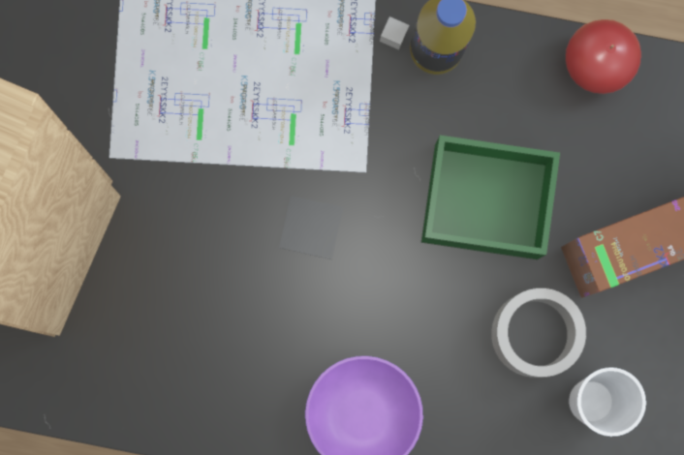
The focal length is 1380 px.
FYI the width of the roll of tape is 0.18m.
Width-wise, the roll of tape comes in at 0.18m.
